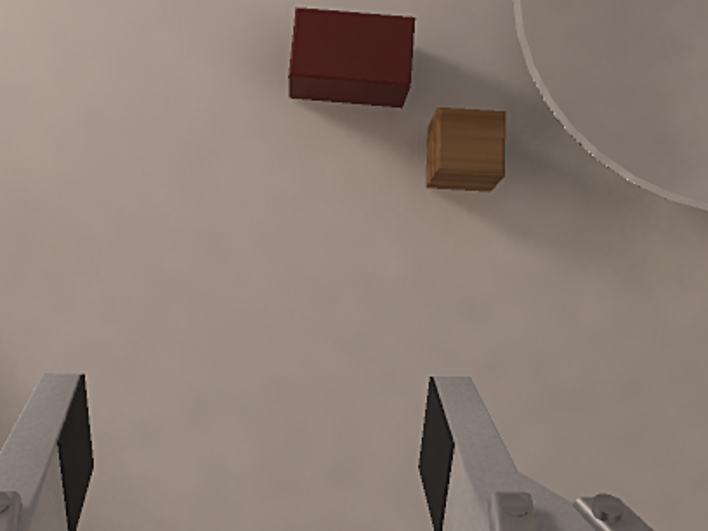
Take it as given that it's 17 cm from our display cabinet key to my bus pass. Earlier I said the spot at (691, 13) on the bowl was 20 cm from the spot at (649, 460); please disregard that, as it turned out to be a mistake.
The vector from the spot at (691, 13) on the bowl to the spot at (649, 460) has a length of 20.5 cm.
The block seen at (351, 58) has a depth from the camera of 33.6 cm.
